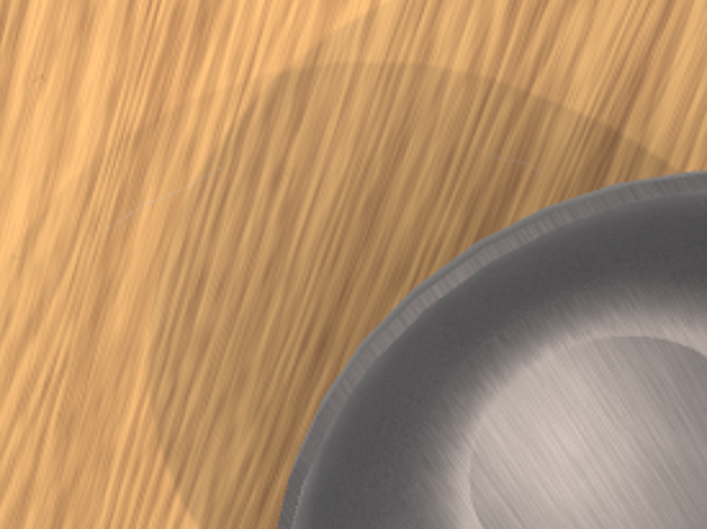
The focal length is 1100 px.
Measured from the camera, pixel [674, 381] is 27 cm away.
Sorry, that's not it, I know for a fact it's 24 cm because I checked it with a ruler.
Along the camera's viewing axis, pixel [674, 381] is 24 cm out.
